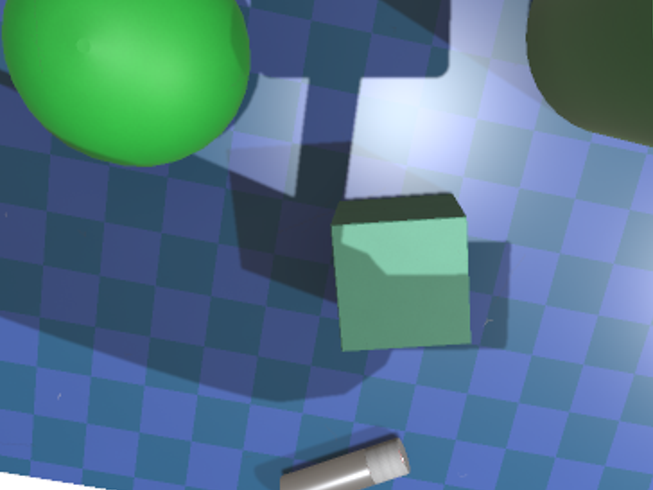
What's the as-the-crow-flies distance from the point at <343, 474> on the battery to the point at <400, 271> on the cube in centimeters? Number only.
9.6
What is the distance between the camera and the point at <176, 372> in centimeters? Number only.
26.1
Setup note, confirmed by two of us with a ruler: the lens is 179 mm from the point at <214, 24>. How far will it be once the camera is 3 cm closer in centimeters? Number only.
14.9
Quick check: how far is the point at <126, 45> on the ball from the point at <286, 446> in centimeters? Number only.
16.5
